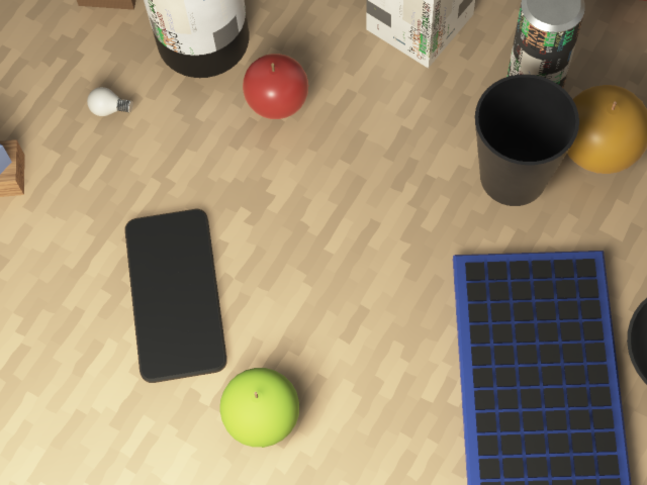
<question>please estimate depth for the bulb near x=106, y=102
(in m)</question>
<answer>1.131</answer>
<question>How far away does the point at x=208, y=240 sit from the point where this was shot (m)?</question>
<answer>1.088</answer>
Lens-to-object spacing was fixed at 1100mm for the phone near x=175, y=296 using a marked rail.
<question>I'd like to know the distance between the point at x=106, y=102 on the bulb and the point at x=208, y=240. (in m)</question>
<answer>0.169</answer>
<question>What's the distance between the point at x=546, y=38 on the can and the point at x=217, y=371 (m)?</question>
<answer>0.403</answer>
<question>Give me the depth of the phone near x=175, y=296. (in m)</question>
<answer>1.1</answer>
